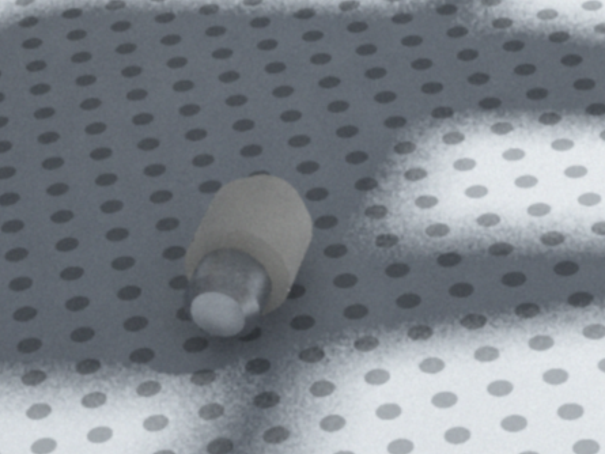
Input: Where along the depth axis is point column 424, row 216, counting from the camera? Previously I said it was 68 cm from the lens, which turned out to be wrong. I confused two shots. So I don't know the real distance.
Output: 53.8 cm
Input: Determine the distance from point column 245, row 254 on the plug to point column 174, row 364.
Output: 2.7 cm
